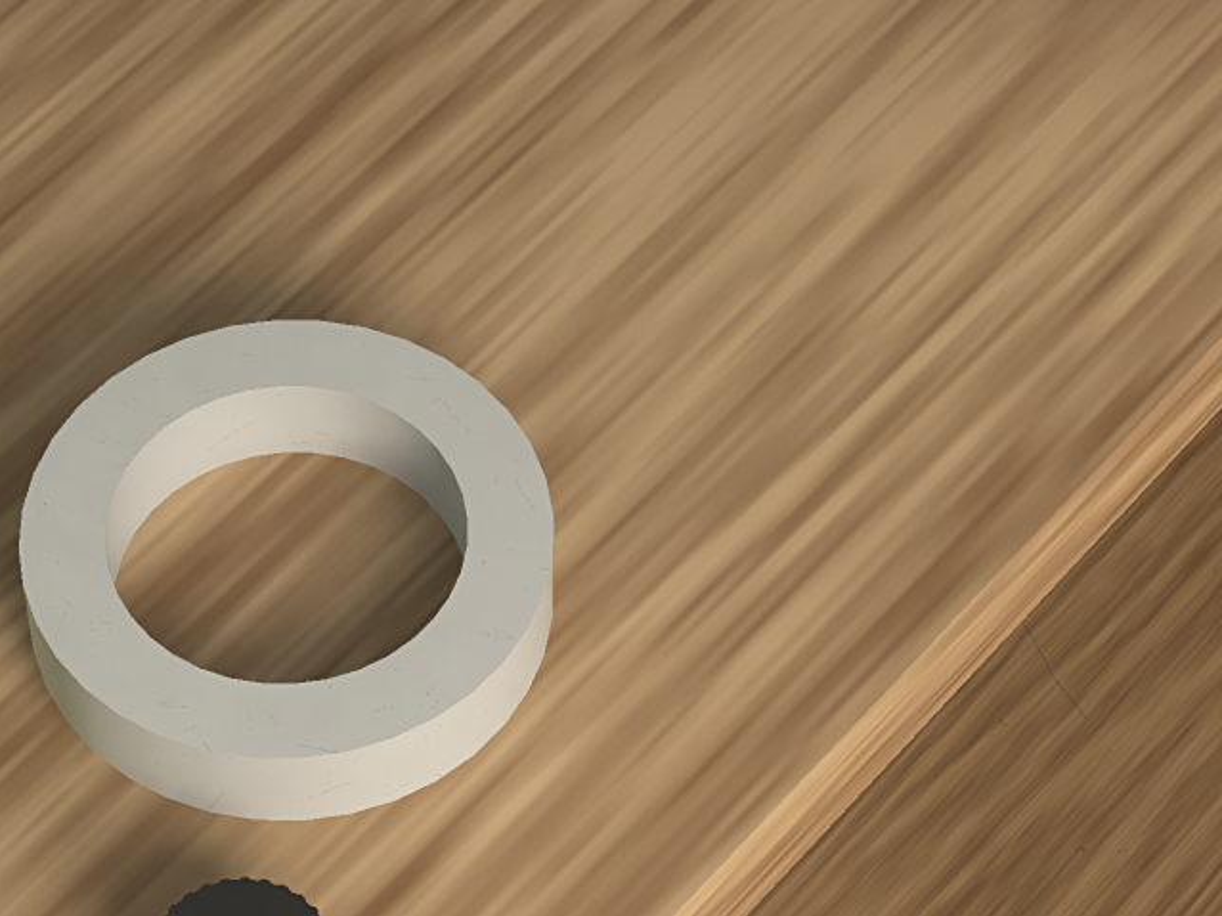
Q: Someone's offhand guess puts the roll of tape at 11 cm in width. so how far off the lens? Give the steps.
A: Physical span ≈ 11.0 cm
Endpoints: (21, 570), (551, 570)
Span in the image = 551 − 21 = 530 px
Focal length ≈ 4420 px
Distance from the camera = focal length × physical span / span in the image = 4420 × 11.0 / 530 = 91.7 cm
